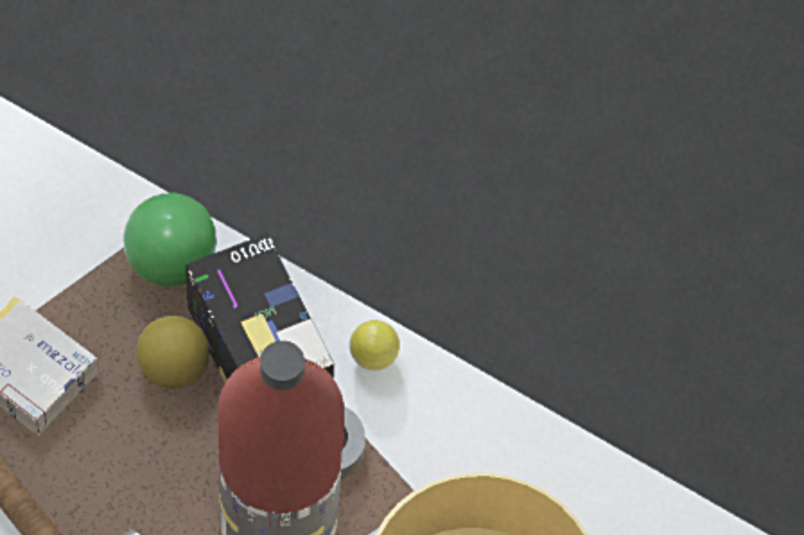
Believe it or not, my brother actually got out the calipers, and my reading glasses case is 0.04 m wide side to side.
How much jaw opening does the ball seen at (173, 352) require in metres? Approximately 0.05 m.
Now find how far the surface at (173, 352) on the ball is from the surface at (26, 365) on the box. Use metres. Approximately 0.12 m.
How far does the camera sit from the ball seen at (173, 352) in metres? Approximately 2.36 m.
